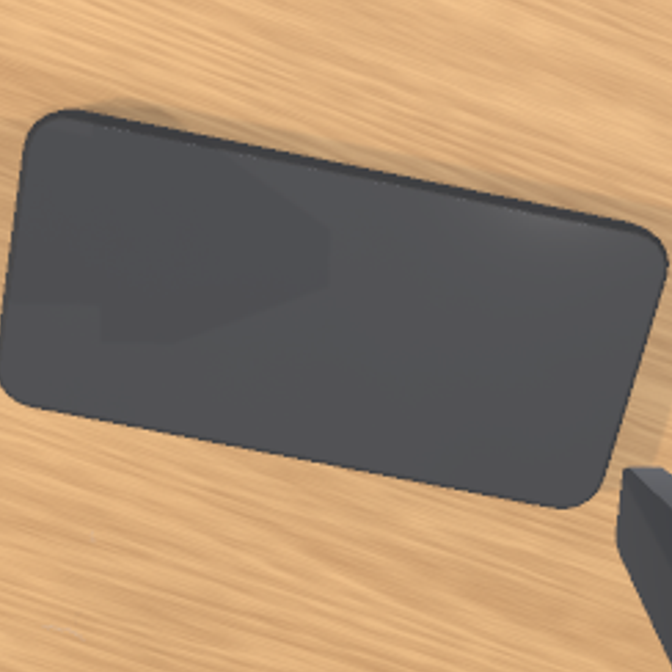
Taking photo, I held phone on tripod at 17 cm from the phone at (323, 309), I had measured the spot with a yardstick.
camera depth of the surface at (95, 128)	16 cm
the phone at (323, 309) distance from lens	17 cm
